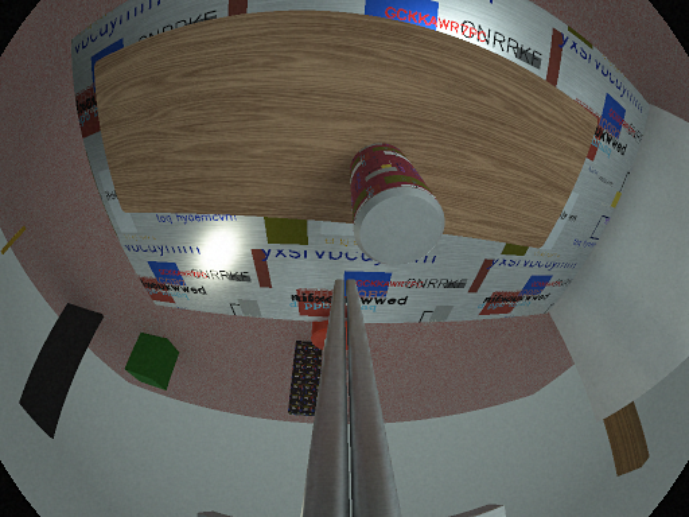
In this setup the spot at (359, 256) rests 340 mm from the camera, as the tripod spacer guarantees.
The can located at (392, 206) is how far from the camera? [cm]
About 15.4 cm.

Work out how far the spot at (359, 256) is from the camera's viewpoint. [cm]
34 cm.

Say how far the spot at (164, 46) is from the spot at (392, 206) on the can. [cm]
About 29.7 cm.

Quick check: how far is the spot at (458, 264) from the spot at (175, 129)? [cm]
About 42.4 cm.

